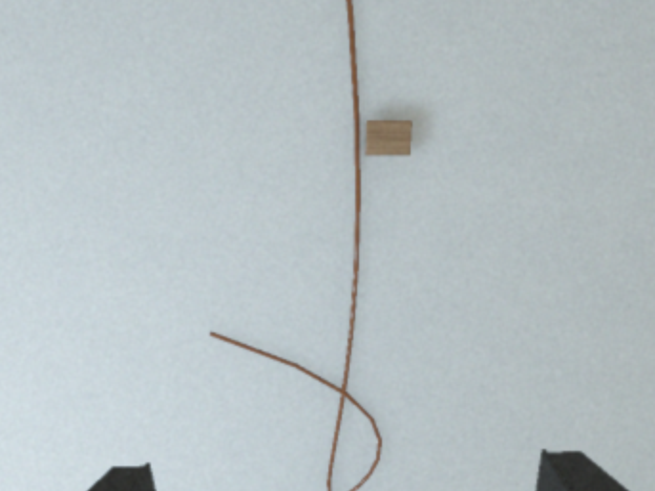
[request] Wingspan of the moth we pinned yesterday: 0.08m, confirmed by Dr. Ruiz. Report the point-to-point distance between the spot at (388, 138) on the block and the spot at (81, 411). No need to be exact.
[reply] Around 0.3m, point to point.
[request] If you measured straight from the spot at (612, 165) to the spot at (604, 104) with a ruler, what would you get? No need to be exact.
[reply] About 0.04m, straight-line.
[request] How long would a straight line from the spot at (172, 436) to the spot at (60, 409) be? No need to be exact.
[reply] Close to 0.09m.
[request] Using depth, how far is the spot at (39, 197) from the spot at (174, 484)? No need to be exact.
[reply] About 0.24m, straight-line.
